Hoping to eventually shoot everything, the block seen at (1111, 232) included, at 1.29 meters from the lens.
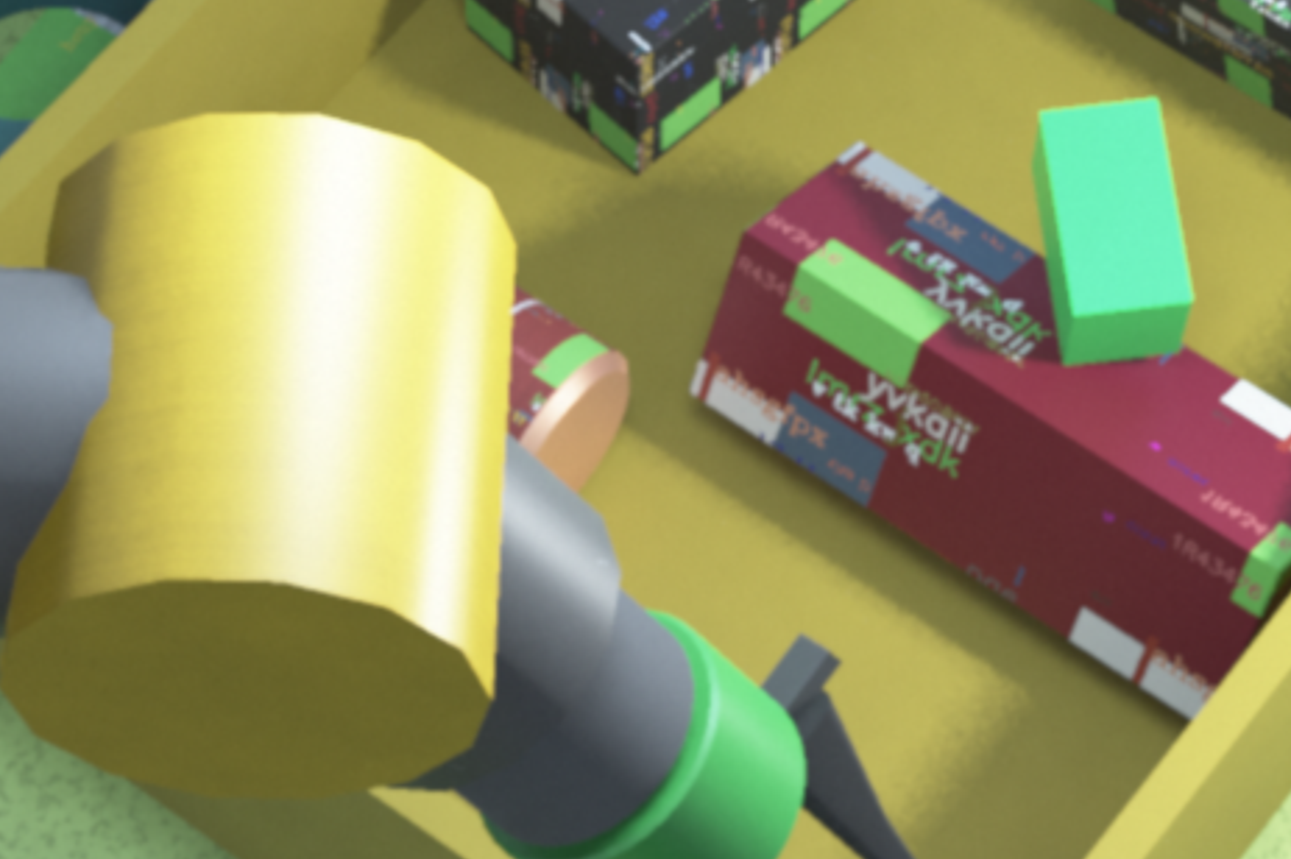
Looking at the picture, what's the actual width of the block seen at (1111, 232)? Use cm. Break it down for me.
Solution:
Depth ≈ 149.3 cm
Endpoints: (1043, 243), (1178, 220)
Size in pixels = sqrt((1178 - 1043)^2 + (243 - 220)^2) = 137 px
Focal length ≈ 5070 px
Physical size = depth * size in pixels / focal length = 149.3 * 137 / 5070 = 4.0 cm
